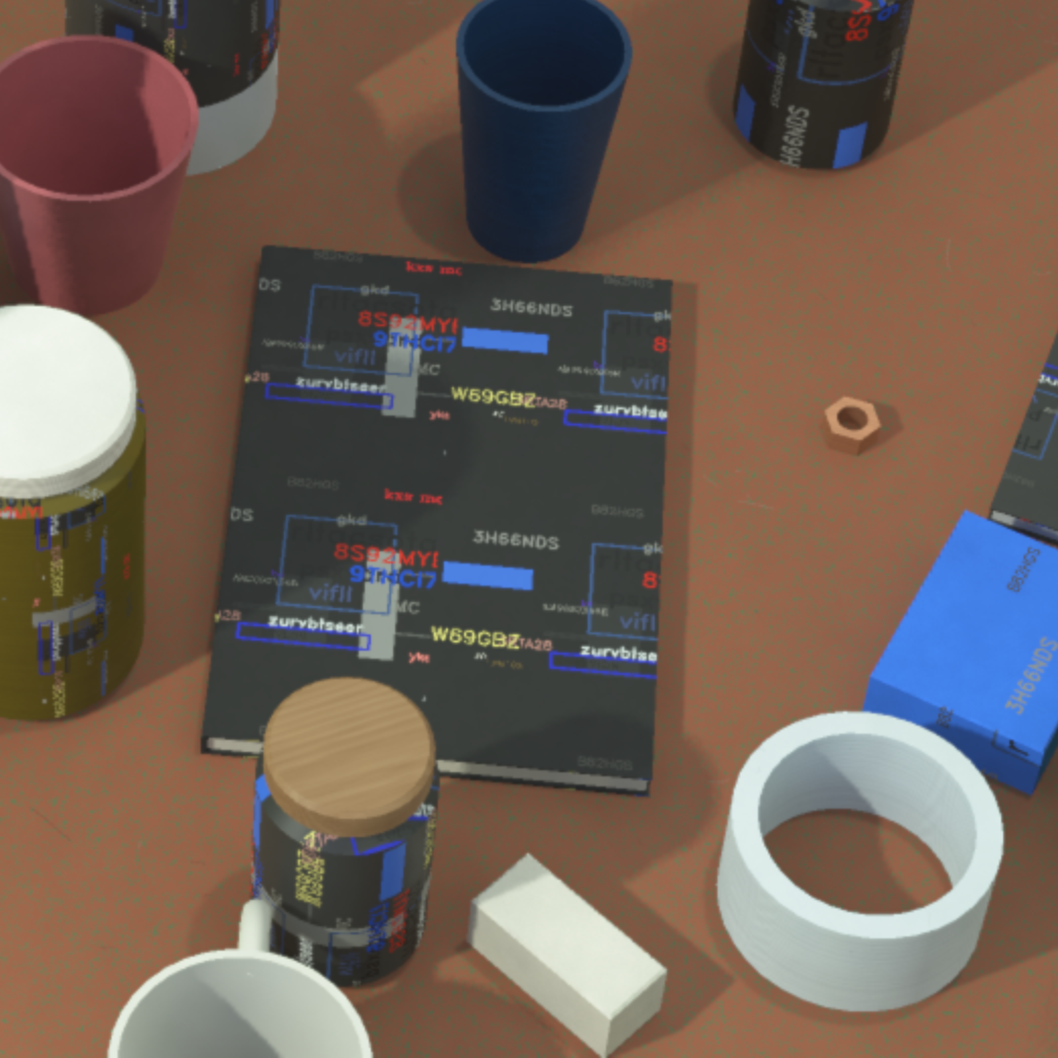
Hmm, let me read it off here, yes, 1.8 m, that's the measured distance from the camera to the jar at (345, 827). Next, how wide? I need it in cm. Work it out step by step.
Depth = 180.0 cm, as given
Endpoints: (254, 825), (432, 837)
Span in the image = √((432 - 254)² + (837 - 825)²) = 178 px
Focal length ≈ 4260 px
Actual span = depth · span in the image / focal length = 180.0 · 178 / 4260 = 7.5 cm
